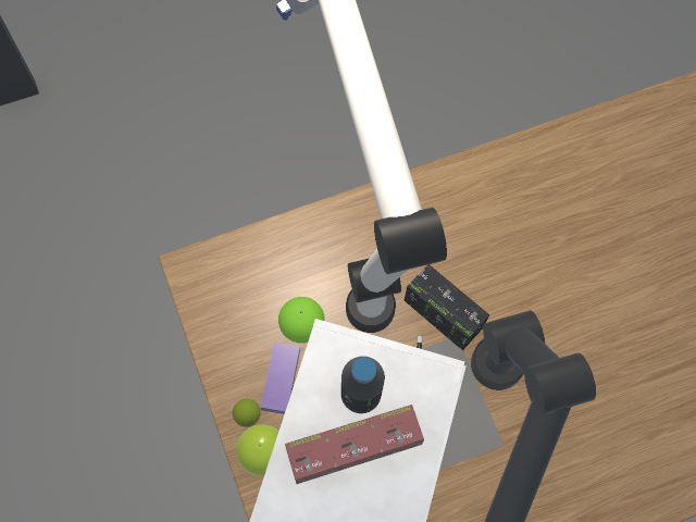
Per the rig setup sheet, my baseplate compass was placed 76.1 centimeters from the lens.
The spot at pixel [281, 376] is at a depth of 160 centimeters.
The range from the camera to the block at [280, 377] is 160 centimeters.
